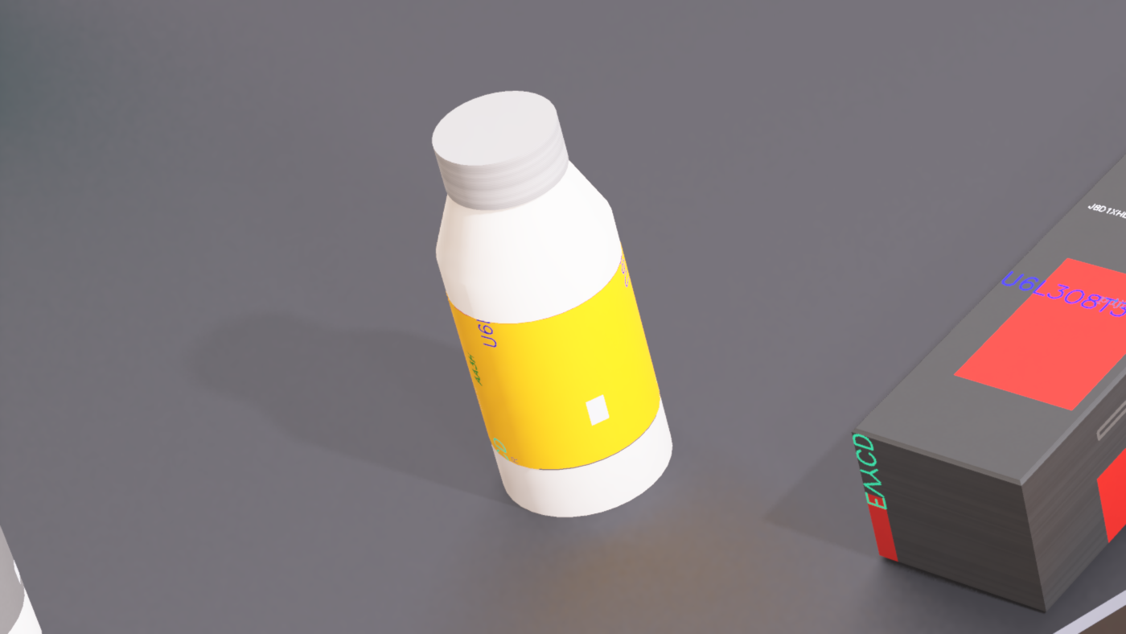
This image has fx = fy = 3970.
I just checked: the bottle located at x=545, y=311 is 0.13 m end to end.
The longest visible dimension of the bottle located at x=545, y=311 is 0.13 m.
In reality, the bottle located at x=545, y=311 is 0.052 m wide.
